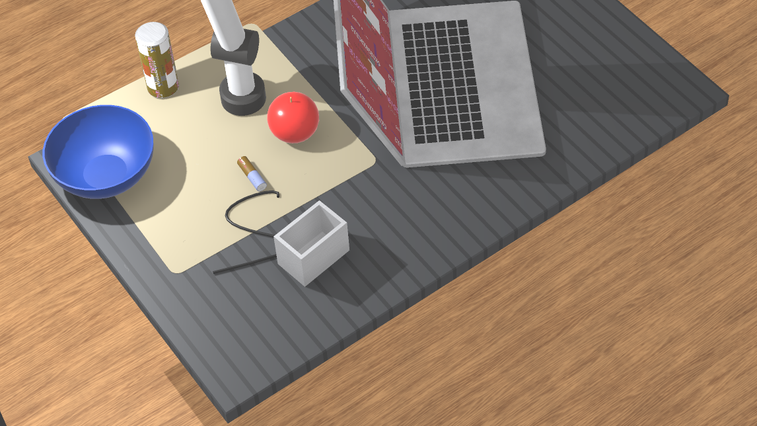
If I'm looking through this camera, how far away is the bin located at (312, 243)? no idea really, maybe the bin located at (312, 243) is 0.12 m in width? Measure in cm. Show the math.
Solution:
Physical span ≈ 11.5 cm
Edge pixels: (282, 267), (341, 218)
Span in pixels = √((341 - 282)² + (267 - 218)²) = 77 px
Focal length ≈ 1600 px
Depth = focal length · physical span / span in pixels = 1600 · 11.5 / 77 = 239.0 cm
